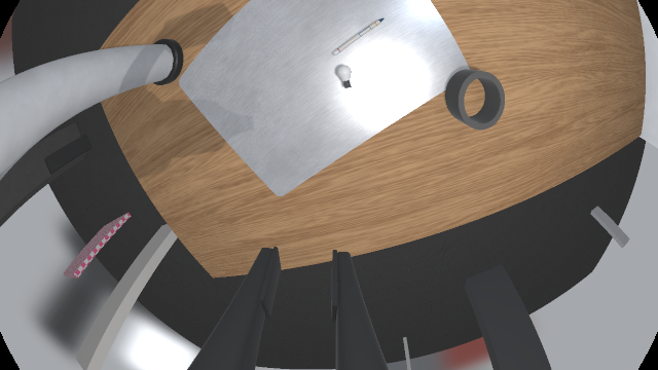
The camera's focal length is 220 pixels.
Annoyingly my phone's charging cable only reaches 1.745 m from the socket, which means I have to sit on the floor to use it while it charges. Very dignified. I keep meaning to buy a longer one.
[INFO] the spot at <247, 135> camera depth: 0.375 m
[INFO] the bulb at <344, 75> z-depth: 0.303 m
